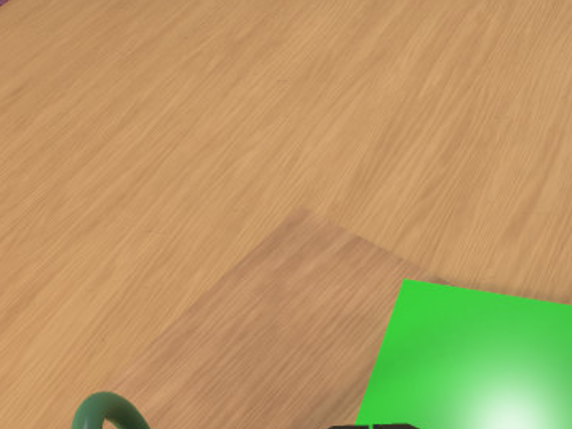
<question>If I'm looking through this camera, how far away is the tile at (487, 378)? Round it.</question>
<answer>29 cm</answer>
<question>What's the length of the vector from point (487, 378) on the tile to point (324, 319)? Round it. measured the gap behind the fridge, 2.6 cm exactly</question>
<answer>9 cm</answer>
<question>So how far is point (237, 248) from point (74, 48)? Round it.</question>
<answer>32 cm</answer>
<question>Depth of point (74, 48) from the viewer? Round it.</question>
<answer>62 cm</answer>
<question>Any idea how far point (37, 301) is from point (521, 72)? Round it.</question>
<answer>35 cm</answer>
